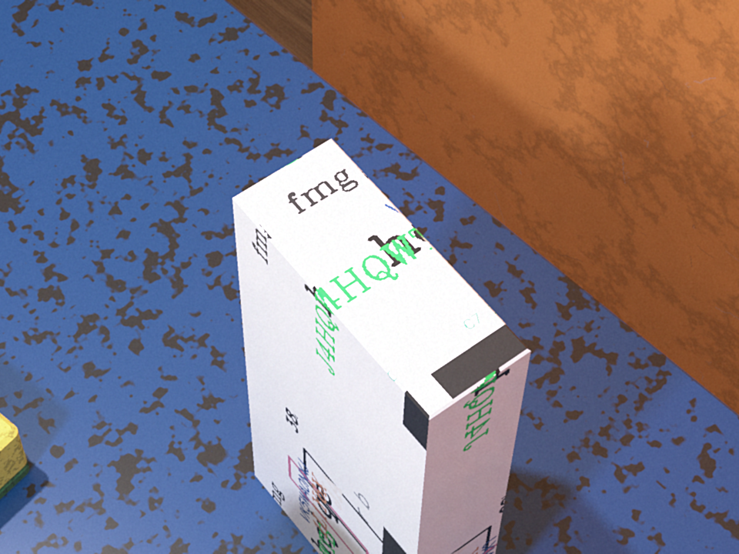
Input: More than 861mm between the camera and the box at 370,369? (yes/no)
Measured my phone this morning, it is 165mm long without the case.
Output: No
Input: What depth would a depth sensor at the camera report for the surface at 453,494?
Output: 565mm
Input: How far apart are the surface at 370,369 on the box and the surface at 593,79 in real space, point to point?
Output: 424mm
